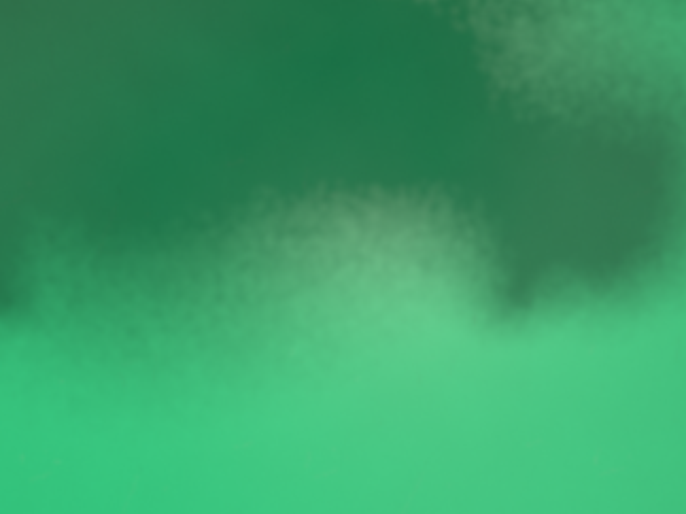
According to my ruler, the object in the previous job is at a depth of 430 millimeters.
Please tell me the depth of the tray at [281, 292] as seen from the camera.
200 millimeters
